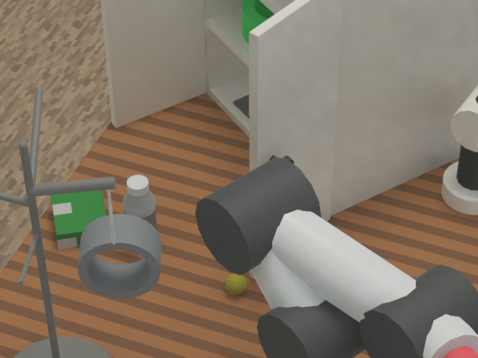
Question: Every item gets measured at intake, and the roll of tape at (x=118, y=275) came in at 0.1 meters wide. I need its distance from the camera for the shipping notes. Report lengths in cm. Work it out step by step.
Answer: Real span ≈ 10.0 cm, as given
Opposite edges: (79, 255), (160, 258)
Span in the image = √((160 - 79)² + (258 - 255)²) = 81 px
Focal length ≈ 1360 px
Depth = focal length × real span / span in the image = 1360 × 10.0 / 81 = 167.9 cm
